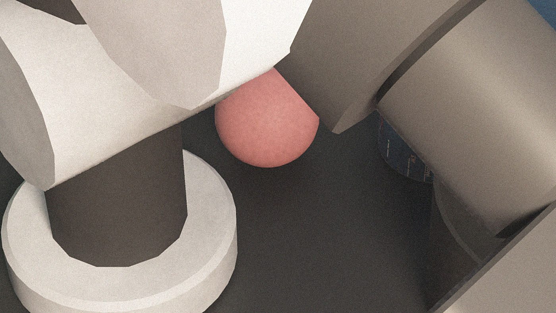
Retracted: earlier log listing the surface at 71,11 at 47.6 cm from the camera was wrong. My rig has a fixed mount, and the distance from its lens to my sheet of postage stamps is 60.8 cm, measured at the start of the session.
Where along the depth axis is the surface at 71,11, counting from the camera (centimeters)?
63 cm.
